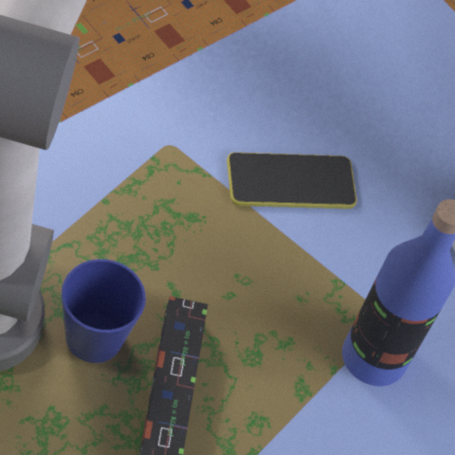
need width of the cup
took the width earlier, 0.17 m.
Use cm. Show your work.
Actual size ≈ 17.0 cm, as given
There's nothing to calculate: the width is 17.0 cm.
